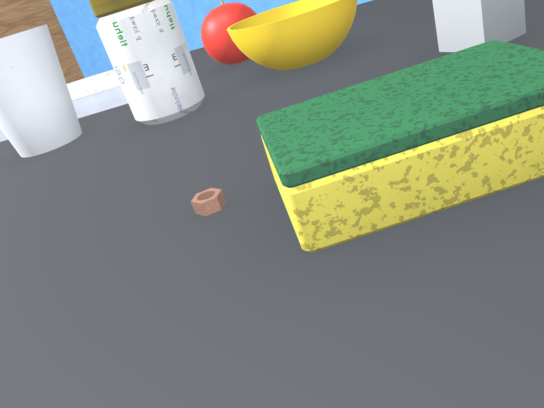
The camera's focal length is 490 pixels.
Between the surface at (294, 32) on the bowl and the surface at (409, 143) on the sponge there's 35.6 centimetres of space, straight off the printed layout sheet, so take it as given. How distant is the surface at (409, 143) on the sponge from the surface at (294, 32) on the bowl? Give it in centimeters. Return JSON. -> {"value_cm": 35.6}
